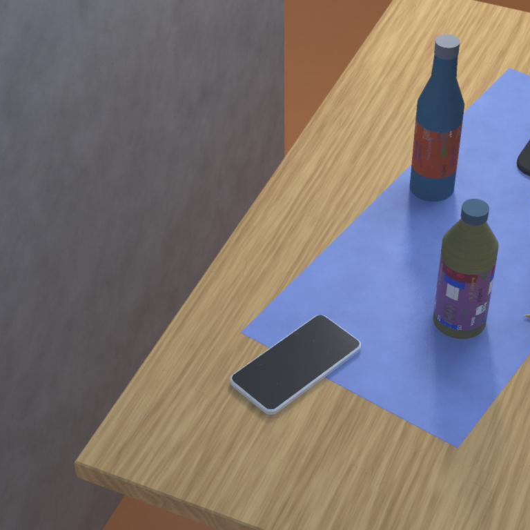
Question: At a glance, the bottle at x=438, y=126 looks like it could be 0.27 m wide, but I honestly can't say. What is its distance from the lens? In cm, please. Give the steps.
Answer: Physical size ≈ 5.8 cm
Endpoints: (416, 115), (462, 120)
Size in pixels = √((462 − 416)² + (120 − 115)²) = 46 px
Focal length ≈ 1210 px
Distance = focal length × physical size ÷ size in pixels = 1210 × 5.8 ÷ 46 = 152.6 cm
